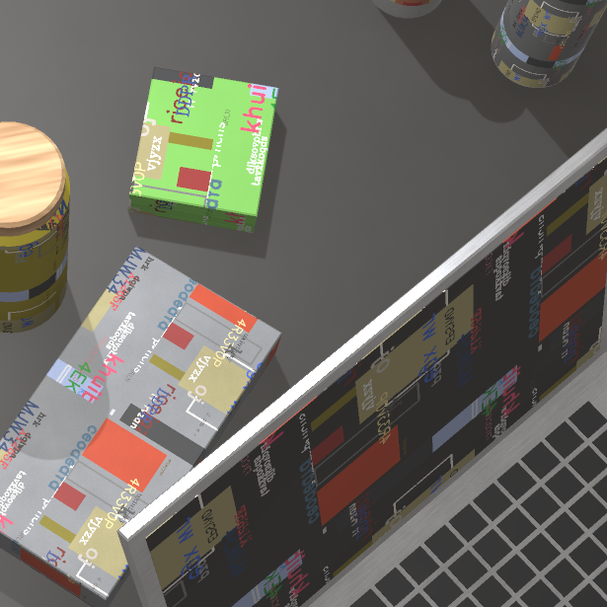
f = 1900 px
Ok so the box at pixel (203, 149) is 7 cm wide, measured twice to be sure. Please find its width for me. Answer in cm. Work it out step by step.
Actual size = 7.0 cm, as given
So the width is 7.0 cm.
